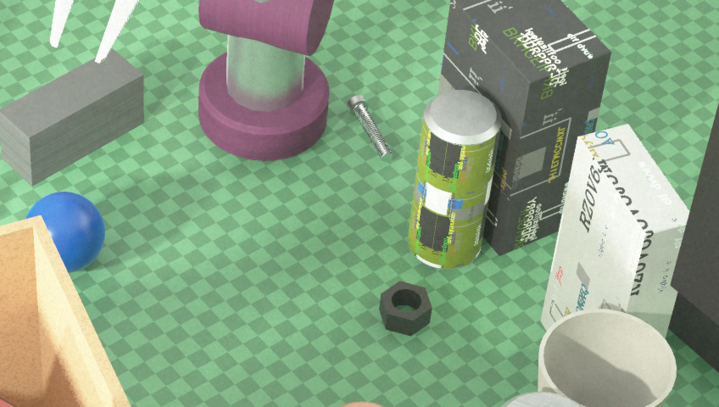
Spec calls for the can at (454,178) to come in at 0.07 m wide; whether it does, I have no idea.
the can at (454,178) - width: 0.05 m
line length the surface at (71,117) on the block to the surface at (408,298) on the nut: 0.28 m
